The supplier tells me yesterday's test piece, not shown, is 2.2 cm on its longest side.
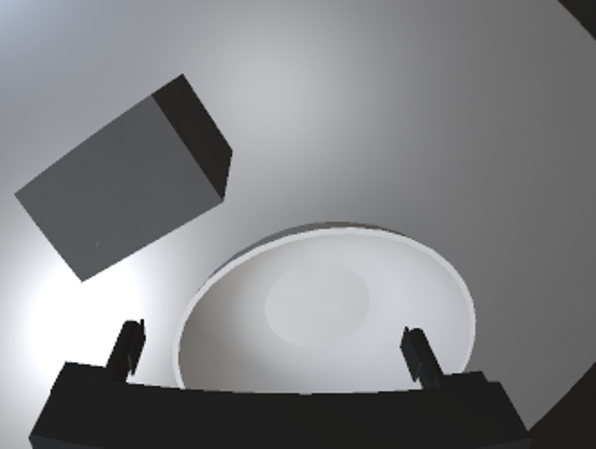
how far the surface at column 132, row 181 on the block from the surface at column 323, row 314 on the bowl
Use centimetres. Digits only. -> 15.9
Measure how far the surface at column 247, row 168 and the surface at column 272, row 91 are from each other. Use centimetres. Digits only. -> 4.4
